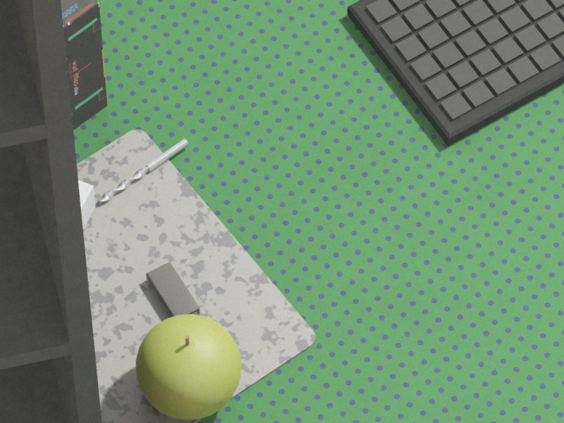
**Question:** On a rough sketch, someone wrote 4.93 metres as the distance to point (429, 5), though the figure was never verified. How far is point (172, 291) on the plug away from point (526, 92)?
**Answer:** Roughly 0.29 metres in a straight line.

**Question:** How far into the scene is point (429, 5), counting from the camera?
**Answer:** Roughly 2.37 metres from the viewpoint.

